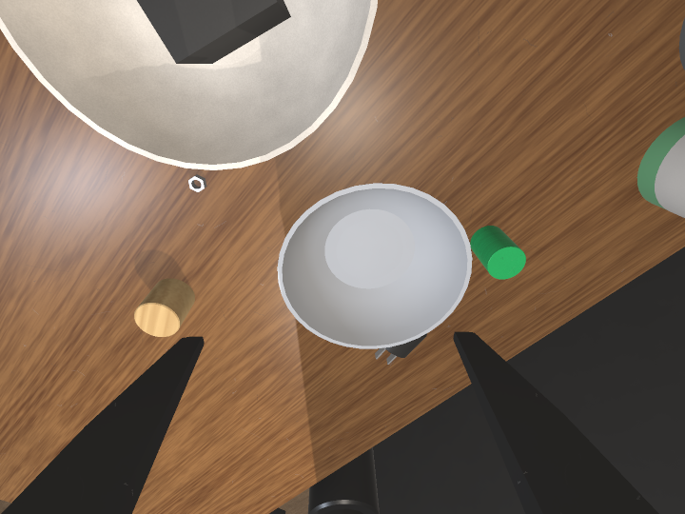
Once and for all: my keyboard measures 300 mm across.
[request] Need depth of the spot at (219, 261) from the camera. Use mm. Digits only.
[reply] 263
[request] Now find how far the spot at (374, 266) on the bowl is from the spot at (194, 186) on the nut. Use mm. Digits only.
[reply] 140
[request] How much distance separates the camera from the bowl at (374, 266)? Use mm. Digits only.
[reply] 263
